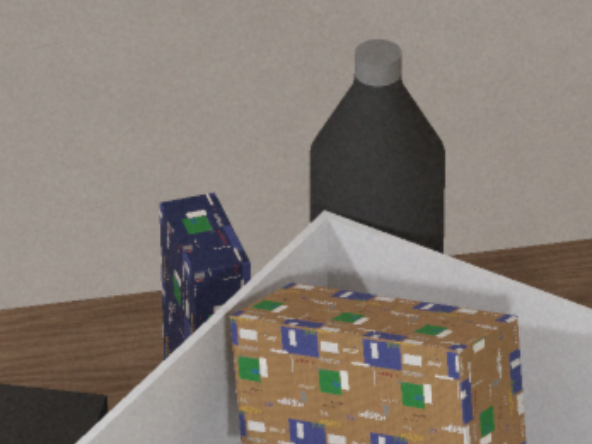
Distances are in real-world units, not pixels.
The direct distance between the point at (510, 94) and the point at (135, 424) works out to 6 feet.
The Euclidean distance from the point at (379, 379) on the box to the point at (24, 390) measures 1 foot.
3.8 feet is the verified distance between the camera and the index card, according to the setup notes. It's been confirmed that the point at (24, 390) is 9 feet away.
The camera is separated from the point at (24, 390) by 9 feet.
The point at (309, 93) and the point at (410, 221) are 5 feet apart.
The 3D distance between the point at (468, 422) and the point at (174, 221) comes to 1 foot.
